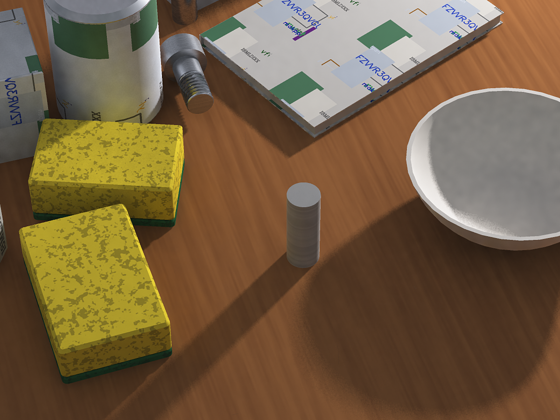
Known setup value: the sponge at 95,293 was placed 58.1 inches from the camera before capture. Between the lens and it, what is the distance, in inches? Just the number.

58.1

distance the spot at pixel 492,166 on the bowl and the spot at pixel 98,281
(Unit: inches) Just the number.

15.6

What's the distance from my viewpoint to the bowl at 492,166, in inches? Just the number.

64.2

